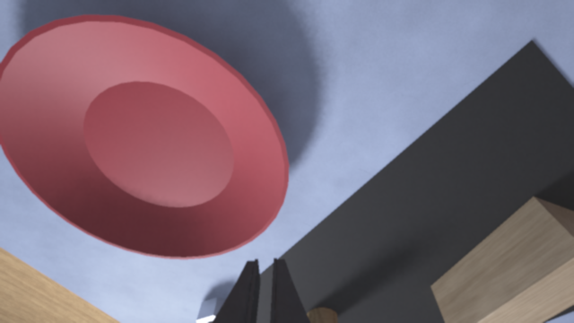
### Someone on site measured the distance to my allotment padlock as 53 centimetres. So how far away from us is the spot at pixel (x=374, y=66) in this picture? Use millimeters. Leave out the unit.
176

